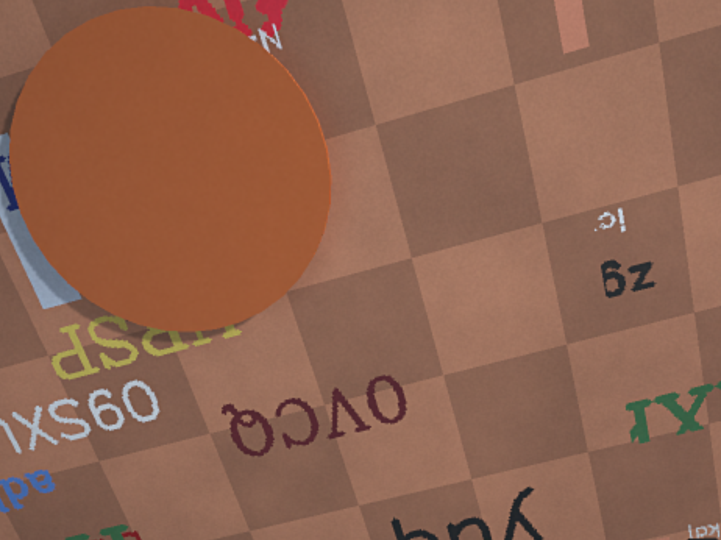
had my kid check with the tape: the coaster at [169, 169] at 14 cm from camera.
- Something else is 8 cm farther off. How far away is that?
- That comes to 22 cm.
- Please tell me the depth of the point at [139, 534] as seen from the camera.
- It's 17.1 cm away.
